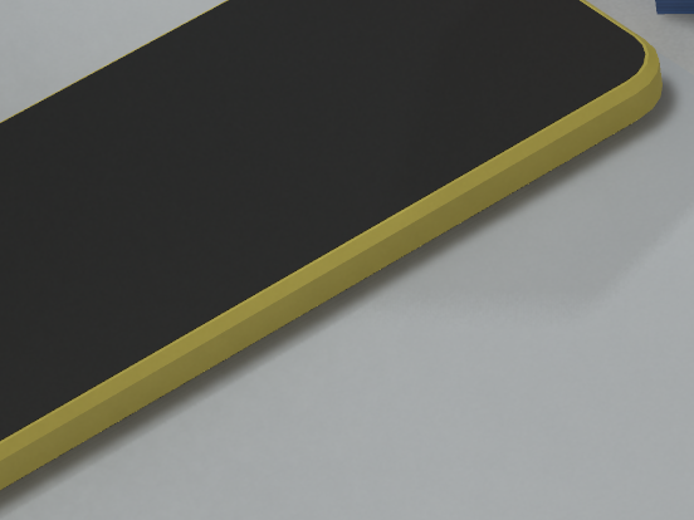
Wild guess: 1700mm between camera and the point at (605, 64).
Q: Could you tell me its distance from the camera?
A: 575mm
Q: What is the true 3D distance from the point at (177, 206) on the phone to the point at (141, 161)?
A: 14mm
